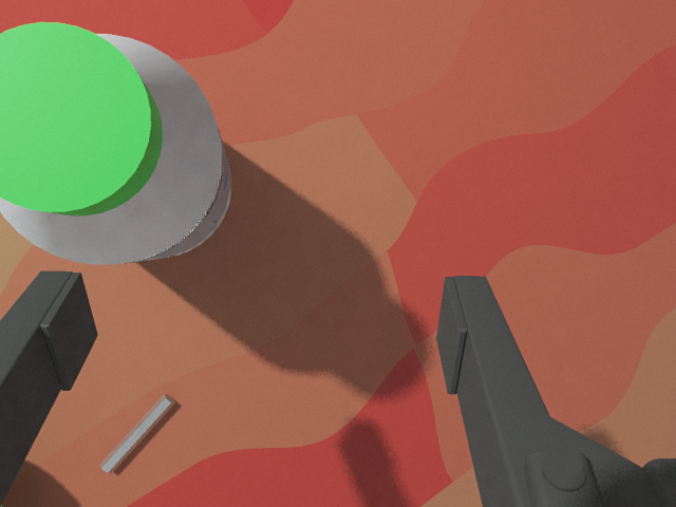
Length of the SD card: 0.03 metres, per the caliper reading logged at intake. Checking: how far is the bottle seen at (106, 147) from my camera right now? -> 0.097 metres
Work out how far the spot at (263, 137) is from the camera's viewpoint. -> 0.204 metres
